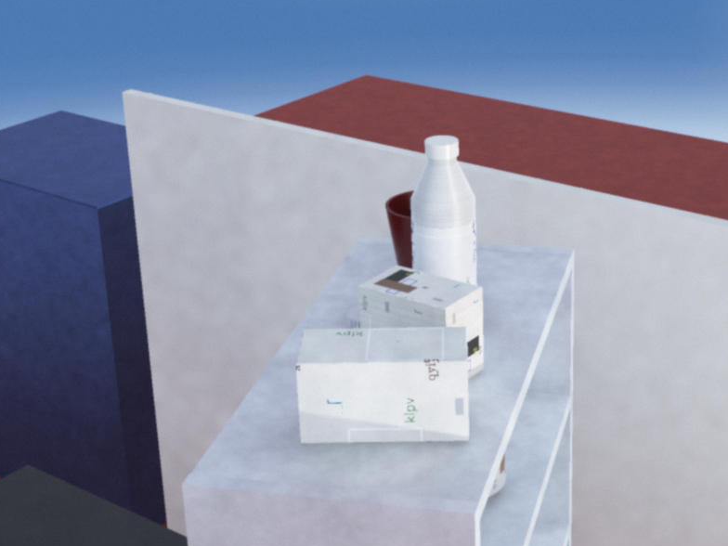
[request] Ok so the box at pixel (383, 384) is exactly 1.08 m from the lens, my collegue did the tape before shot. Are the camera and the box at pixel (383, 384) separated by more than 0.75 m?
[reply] yes
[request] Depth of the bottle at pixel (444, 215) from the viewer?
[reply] 1.21 m
